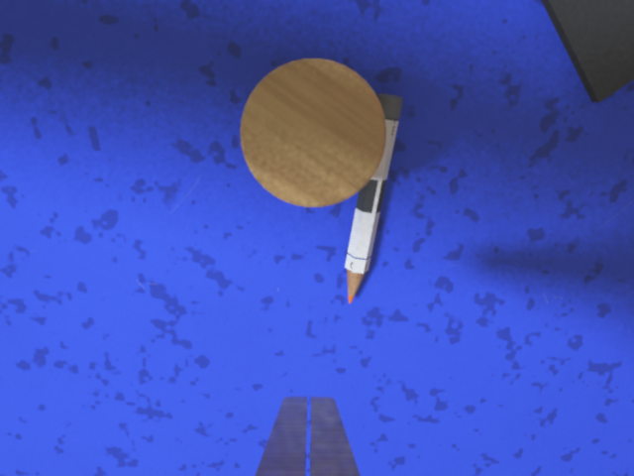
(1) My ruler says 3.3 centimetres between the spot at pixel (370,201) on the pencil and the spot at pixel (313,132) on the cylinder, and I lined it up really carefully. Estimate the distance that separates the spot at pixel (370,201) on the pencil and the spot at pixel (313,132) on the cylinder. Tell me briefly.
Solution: 3.3 centimetres
